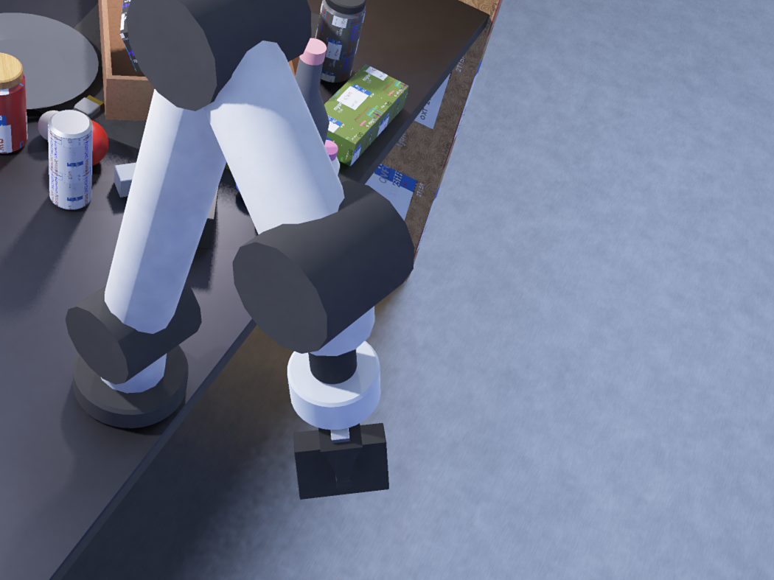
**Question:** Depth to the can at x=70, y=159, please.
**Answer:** 139.6cm

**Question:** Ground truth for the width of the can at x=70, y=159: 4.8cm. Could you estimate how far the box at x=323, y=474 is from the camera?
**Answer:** 101.3cm

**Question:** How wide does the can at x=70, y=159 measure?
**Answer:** 4.8cm

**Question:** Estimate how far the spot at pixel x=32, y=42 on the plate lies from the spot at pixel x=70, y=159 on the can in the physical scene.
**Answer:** 33.4cm

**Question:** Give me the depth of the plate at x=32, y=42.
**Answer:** 153.1cm

